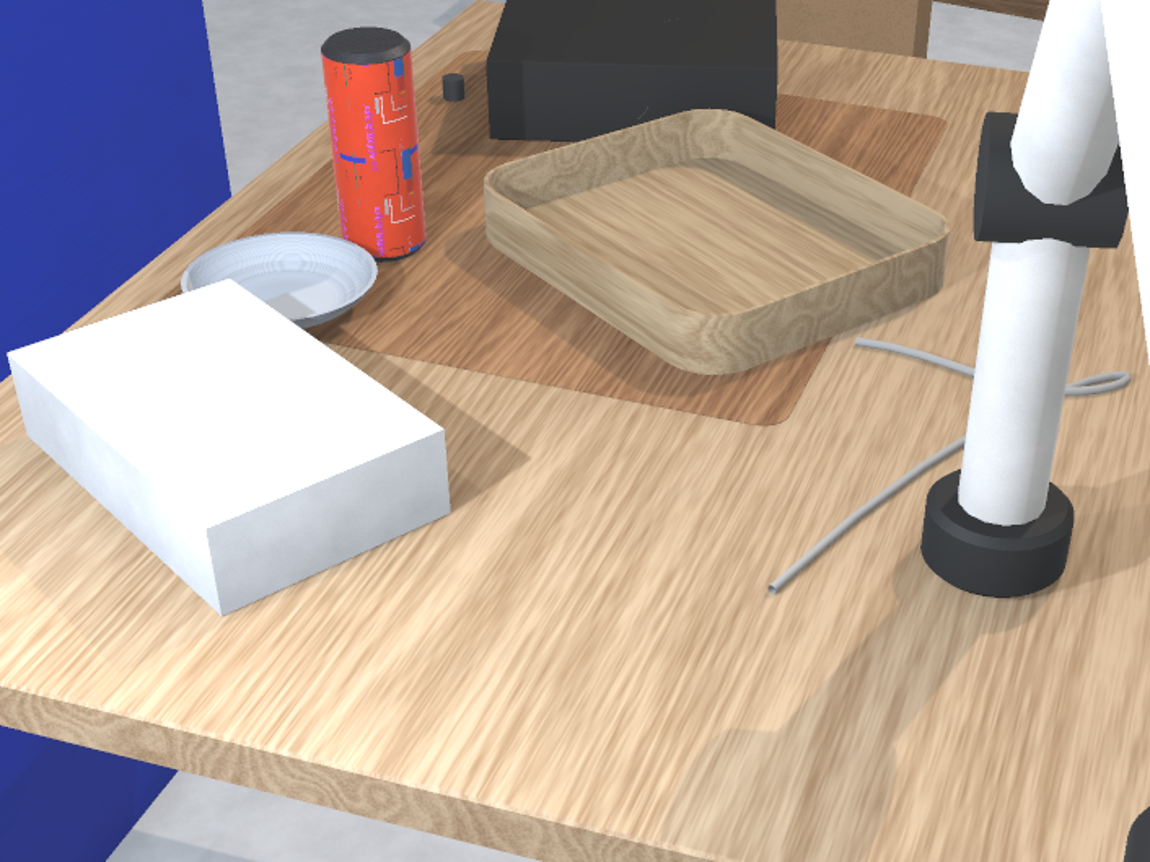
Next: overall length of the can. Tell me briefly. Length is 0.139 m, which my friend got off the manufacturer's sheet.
It's 0.139 m long.
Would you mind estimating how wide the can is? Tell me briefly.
0.052 m
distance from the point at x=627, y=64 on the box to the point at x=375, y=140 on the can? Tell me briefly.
It comes to 0.245 m.
